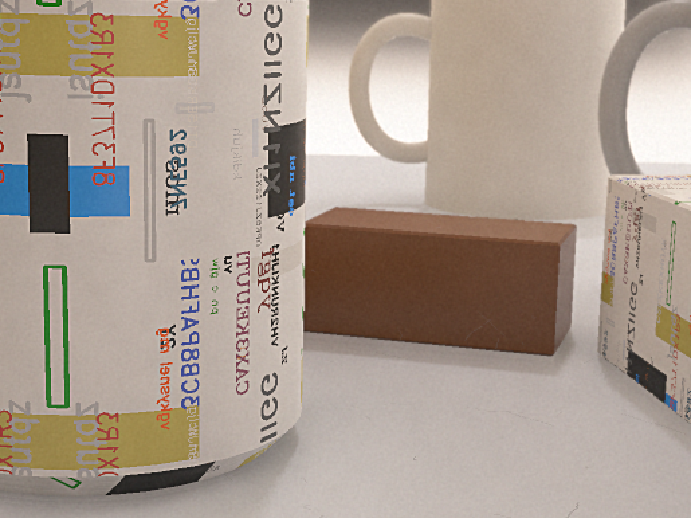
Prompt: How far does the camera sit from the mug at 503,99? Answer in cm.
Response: 57.6 cm

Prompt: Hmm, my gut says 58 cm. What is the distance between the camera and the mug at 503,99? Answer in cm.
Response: 57.6 cm

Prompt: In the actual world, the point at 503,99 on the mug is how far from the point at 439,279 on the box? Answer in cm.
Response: 22.2 cm

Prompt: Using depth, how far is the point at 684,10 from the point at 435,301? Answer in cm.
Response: 14.9 cm

